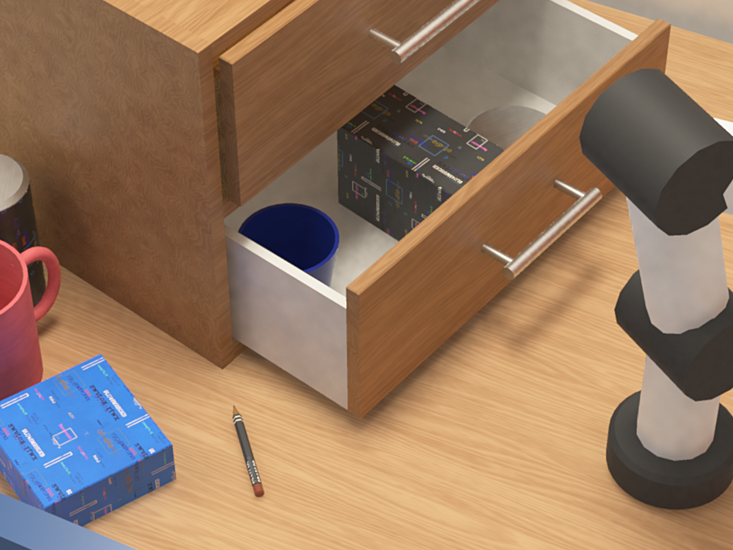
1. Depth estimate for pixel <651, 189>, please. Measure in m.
Somewhere near 1.29m.
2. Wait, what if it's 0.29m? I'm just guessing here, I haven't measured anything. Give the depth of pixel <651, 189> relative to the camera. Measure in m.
Pixel <651, 189> sits about 1.29m away.
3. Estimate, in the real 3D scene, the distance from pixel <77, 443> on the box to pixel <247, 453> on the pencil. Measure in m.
Roughly 0.12m in a straight line.
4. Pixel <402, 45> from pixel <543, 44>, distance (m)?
Roughly 0.28m in a straight line.
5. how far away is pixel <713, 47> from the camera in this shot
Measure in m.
Approximately 1.9m.
